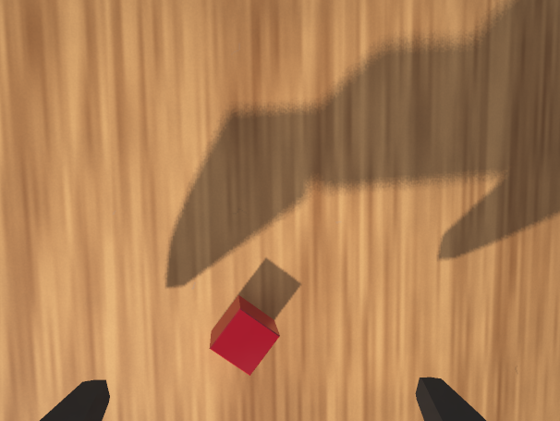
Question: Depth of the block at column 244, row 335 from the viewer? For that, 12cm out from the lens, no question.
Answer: 12cm from the camera.

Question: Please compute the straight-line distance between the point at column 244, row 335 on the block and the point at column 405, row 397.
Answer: It comes to 7cm.

